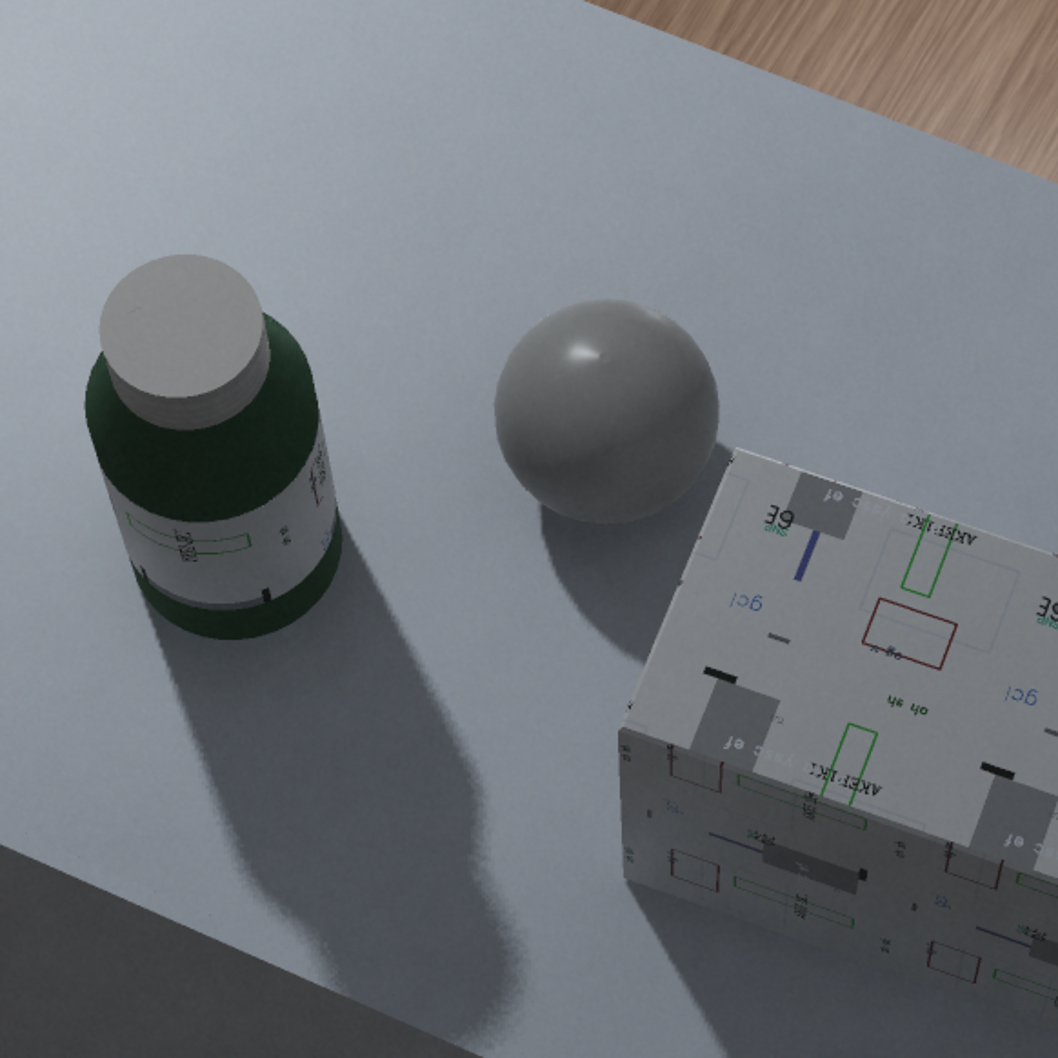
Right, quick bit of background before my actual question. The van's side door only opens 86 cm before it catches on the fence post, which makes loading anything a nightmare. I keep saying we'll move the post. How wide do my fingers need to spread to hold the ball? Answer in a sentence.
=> It measures about 4 cm.
